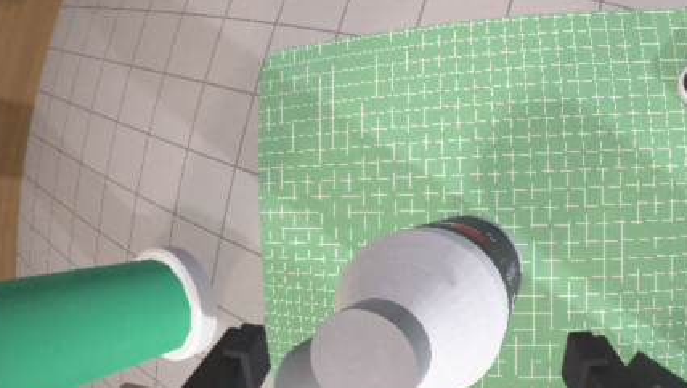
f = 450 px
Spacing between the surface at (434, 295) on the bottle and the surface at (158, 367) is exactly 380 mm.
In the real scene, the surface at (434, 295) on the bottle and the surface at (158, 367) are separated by 380 mm, point to point.
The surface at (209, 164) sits 377 mm from the camera.
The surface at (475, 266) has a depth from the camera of 159 mm.
